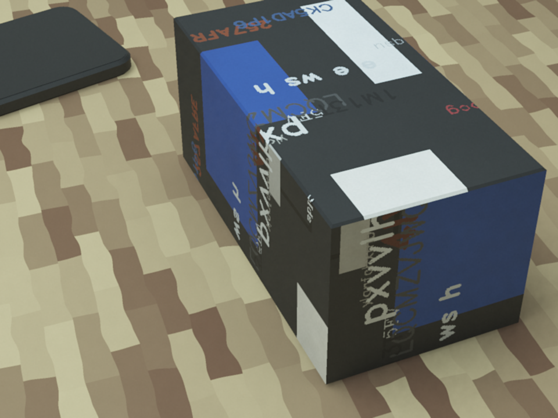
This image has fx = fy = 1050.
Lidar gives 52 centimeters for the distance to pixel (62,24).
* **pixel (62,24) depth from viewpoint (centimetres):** 52
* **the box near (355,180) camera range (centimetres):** 31.7
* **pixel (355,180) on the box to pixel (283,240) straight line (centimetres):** 3.9
